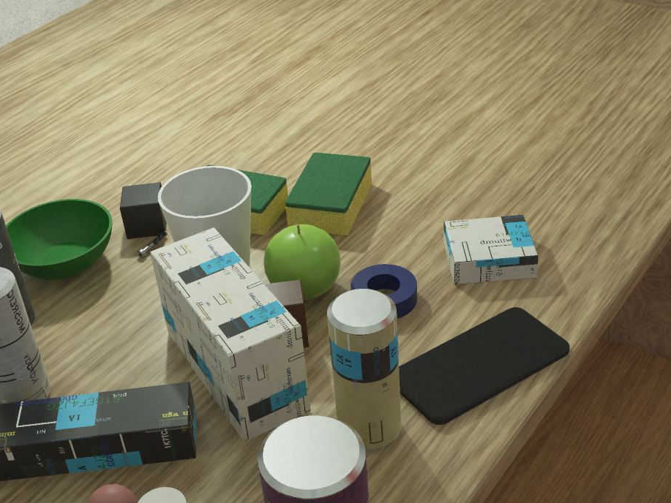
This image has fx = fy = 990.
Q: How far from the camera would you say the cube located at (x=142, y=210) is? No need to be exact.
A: 42 inches
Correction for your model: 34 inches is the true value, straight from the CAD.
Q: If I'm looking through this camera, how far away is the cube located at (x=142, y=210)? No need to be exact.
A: 34 inches
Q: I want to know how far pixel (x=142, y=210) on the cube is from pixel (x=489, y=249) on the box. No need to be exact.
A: 12 inches
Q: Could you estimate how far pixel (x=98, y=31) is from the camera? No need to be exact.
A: 49 inches
